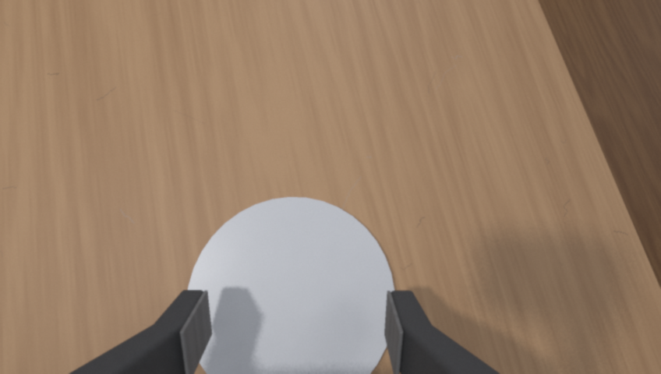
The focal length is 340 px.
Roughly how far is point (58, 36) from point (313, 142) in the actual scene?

14.4 centimetres

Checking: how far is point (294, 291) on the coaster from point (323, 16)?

14.9 centimetres

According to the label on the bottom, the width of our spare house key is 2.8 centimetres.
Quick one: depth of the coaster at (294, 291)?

15.3 centimetres

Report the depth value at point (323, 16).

19.2 centimetres

